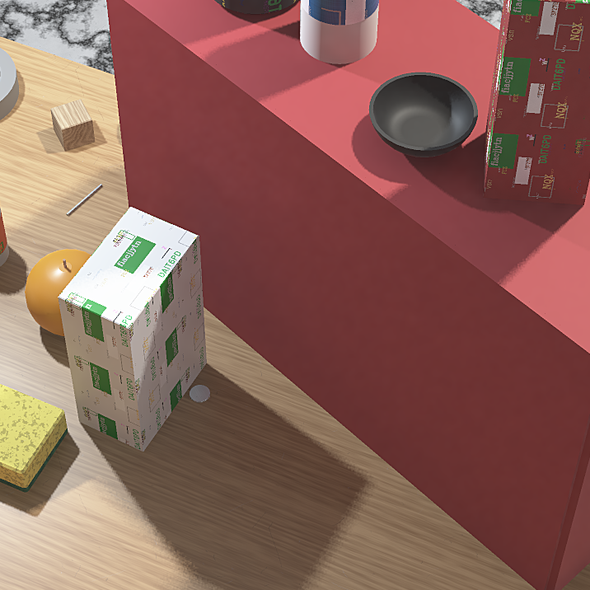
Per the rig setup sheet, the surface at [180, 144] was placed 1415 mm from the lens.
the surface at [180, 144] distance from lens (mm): 1415
